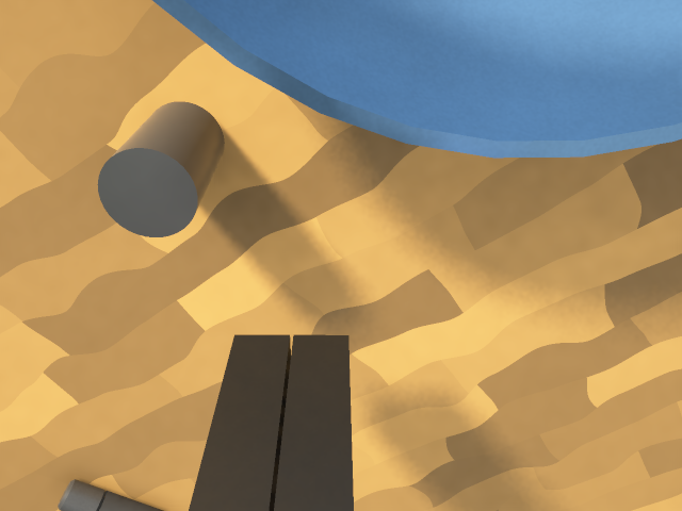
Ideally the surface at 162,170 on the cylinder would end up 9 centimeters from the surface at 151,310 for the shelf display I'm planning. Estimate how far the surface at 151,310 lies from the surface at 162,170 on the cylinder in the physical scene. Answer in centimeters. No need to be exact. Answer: 7
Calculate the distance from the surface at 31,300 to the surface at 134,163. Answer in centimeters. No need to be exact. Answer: 8
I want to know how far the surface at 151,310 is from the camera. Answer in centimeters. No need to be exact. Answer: 16
